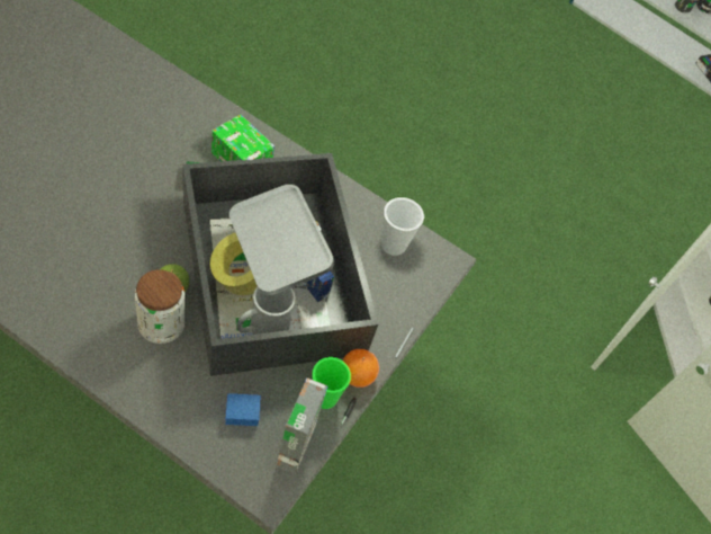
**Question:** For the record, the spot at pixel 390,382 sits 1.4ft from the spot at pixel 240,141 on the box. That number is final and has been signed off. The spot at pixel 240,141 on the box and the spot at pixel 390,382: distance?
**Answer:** 1.4ft

